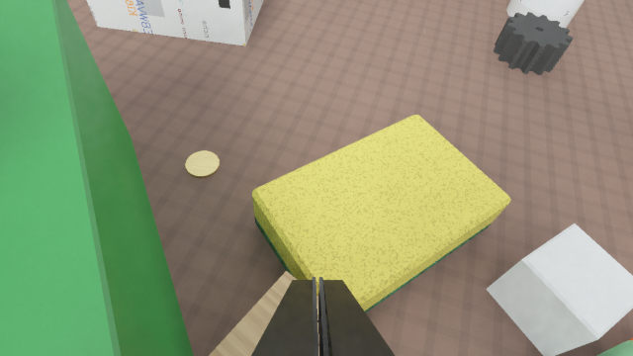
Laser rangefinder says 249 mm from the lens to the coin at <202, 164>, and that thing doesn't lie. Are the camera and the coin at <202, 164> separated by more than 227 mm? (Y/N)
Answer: Y.
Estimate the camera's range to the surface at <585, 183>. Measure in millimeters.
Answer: 268
